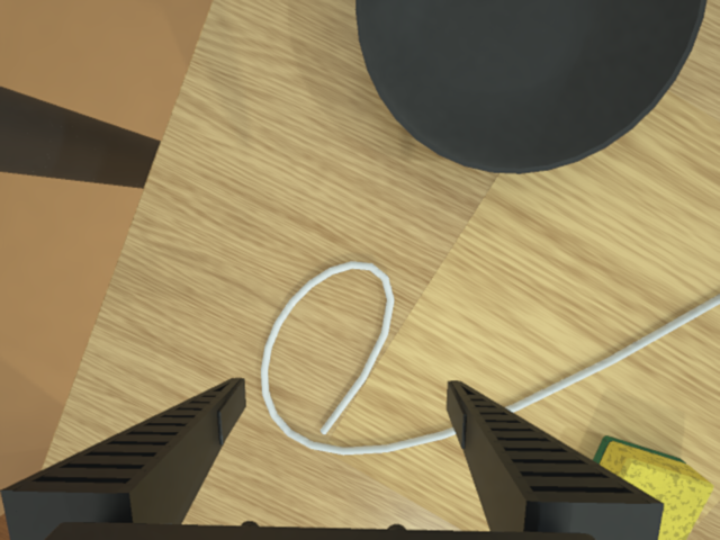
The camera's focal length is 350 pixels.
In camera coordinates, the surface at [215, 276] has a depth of 25 cm.
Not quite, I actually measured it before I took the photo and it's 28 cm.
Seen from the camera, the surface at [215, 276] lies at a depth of 28 cm.
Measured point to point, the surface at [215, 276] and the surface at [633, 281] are 32 cm apart.
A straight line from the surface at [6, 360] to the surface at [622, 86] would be 205 cm long.
